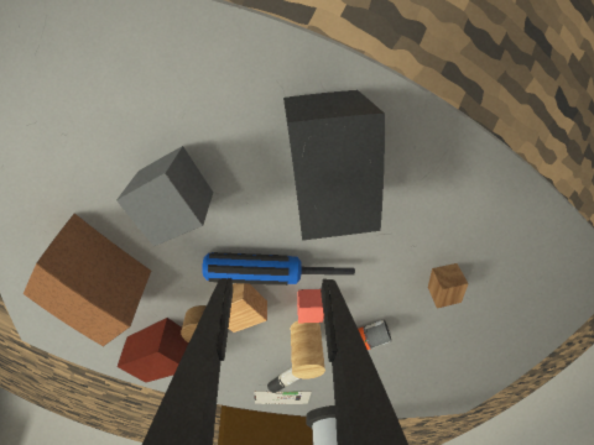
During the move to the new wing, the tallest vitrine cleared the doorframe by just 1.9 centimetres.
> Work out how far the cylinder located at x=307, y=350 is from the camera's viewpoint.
Roughly 27.7 centimetres.
